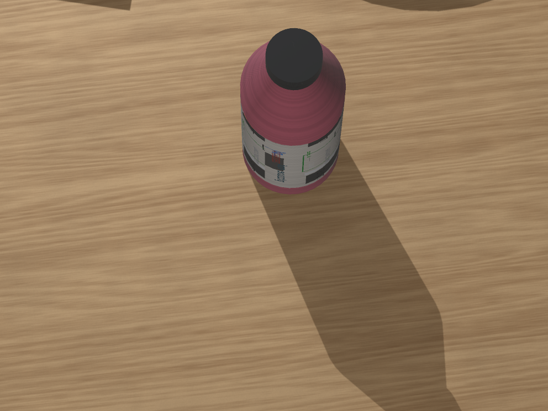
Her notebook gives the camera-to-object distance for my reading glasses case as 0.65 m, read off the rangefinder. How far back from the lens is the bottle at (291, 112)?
The distance from the camera to the bottle at (291, 112) is 1.21 m.
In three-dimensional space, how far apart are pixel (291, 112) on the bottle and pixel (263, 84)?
Measured point to point, pixel (291, 112) on the bottle and pixel (263, 84) are 0.02 m apart.
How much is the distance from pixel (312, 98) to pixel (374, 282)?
In the real scene, pixel (312, 98) and pixel (374, 282) are separated by 0.17 m, point to point.
